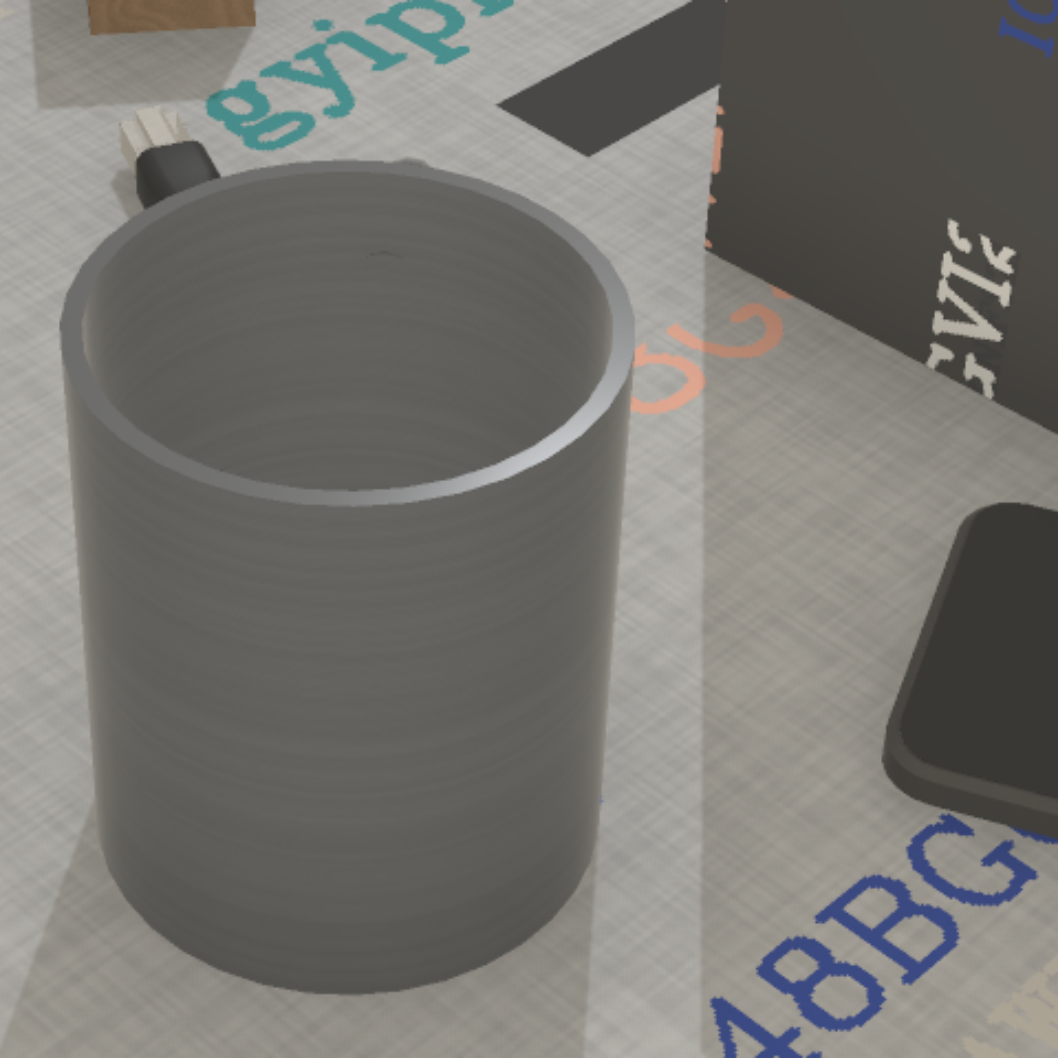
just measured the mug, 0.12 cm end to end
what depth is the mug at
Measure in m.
0.401 metres
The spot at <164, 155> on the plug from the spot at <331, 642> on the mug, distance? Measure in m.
0.209 metres
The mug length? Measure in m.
It looks closer to 0.12 metres, so I'd double-check that 0.12 cm.
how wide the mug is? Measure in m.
0.074 metres
